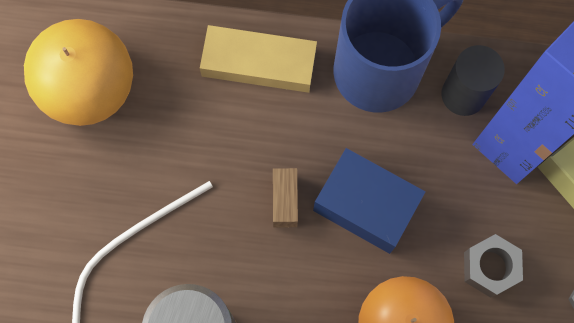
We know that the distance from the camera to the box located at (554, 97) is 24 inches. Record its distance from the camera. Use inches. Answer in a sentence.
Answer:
It's 24 inches away.
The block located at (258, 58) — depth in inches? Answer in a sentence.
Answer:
That's 31 inches.
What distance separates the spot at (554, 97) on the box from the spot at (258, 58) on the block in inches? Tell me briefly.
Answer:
11.1 inches
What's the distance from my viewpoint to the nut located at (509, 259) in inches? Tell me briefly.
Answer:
29.4 inches.
